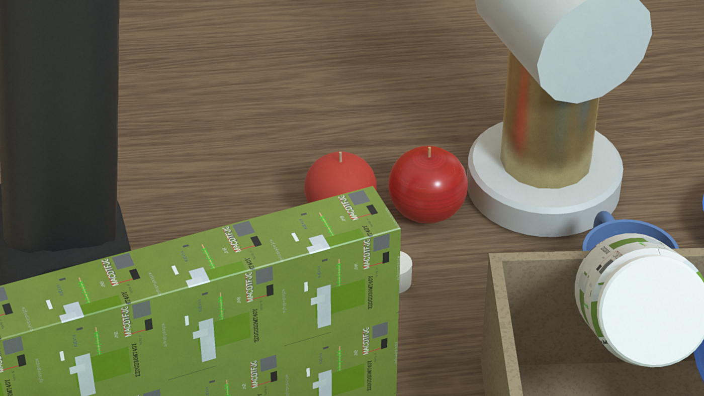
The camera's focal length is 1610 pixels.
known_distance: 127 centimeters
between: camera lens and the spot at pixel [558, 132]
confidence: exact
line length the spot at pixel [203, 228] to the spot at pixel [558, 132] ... 29.8 centimeters.
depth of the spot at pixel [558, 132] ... 127 centimeters.
